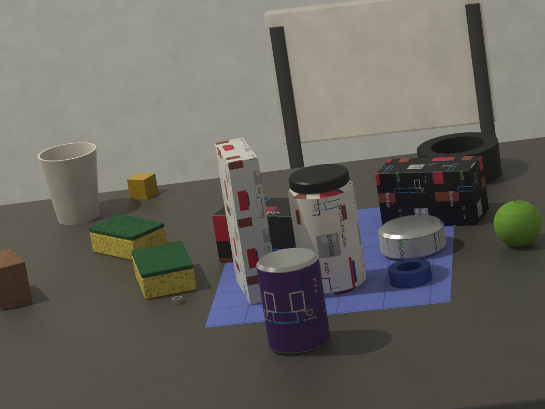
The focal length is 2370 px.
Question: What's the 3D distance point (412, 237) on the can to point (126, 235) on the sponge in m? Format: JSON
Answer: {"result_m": 0.41}

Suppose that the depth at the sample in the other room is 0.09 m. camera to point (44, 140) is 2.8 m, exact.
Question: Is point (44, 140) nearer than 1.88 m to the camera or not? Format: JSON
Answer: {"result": false}

